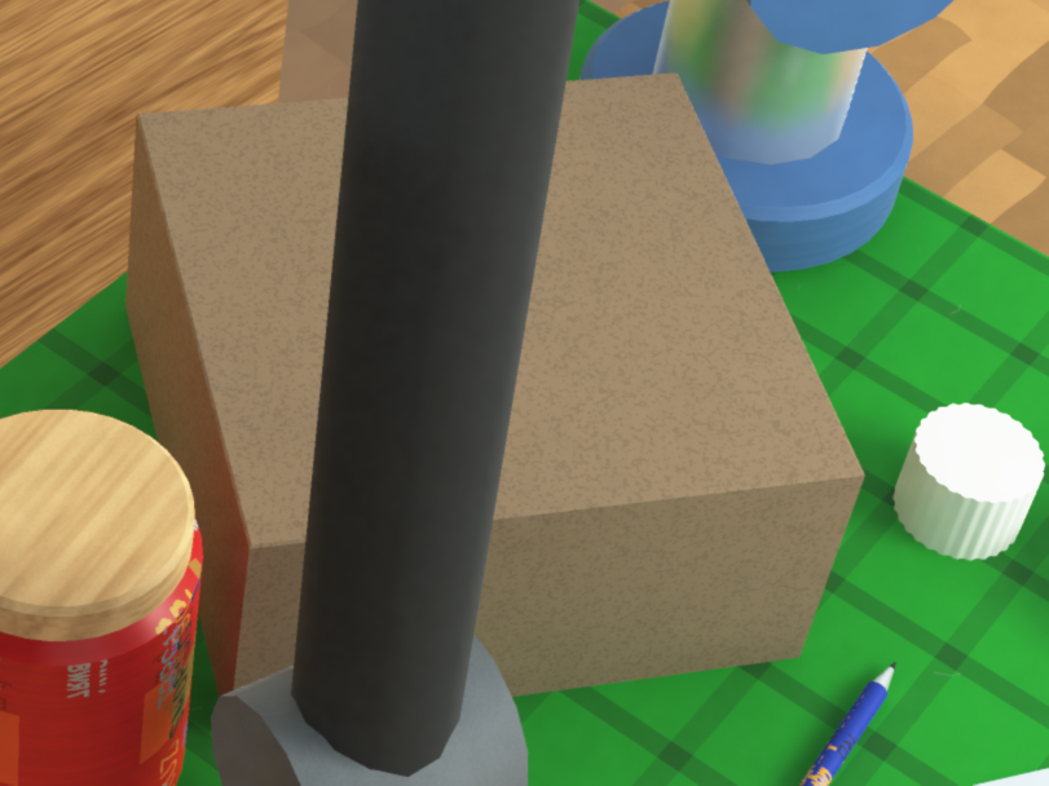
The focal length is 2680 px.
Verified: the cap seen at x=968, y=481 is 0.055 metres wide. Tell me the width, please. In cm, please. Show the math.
Physical size = 5.5 cm, as given
No estimate is needed, so the answer is 5.5 cm.
